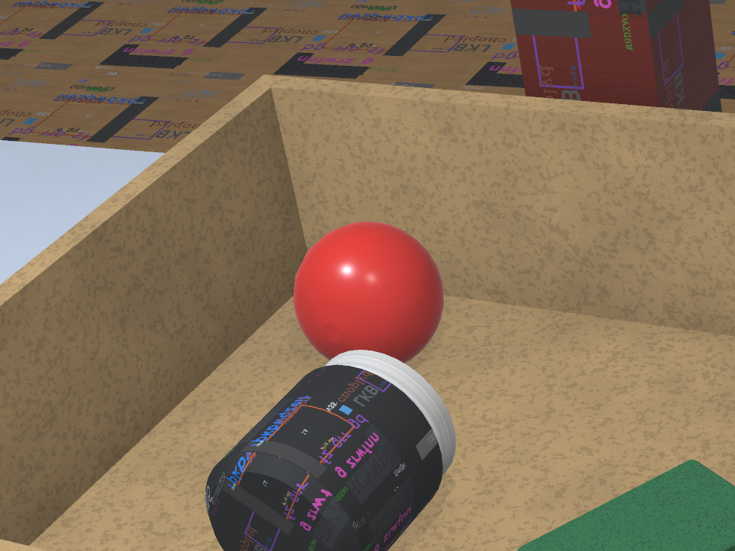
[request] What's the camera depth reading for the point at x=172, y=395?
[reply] Maybe 110 centimeters.
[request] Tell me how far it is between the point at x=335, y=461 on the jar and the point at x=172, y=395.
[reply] My estimate is 21.5 centimeters.
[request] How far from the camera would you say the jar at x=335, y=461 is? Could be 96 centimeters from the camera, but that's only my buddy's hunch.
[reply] The depth is 90.4 centimeters.
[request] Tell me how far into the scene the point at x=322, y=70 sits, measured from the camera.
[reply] 322.1 centimeters.
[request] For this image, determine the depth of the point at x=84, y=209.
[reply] 133.3 centimeters, roughly.
